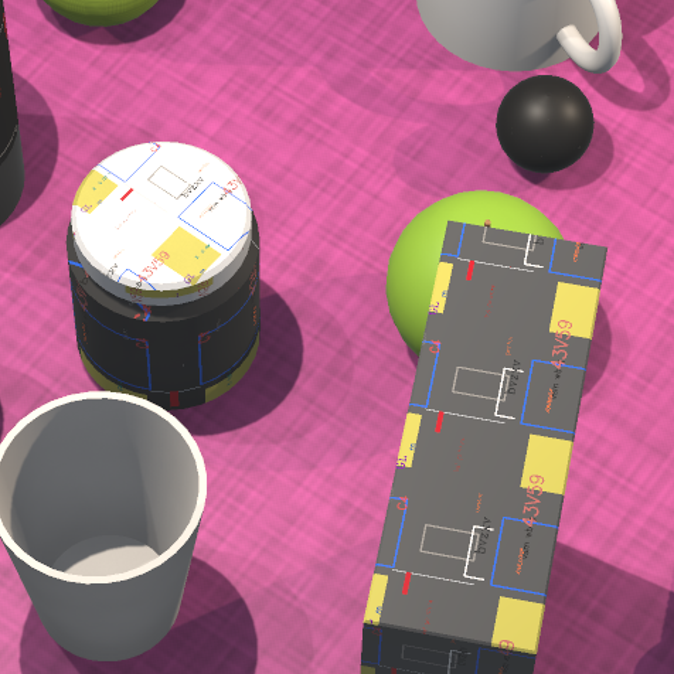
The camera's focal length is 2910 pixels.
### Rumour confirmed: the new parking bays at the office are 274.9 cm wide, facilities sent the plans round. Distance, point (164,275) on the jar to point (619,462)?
approx. 21.2 cm

